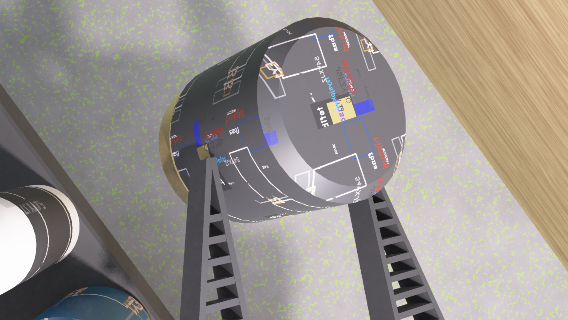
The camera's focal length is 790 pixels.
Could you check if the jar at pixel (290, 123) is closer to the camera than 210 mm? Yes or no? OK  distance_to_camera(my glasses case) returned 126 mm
No
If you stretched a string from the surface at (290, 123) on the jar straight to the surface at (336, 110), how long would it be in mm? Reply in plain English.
~24 mm
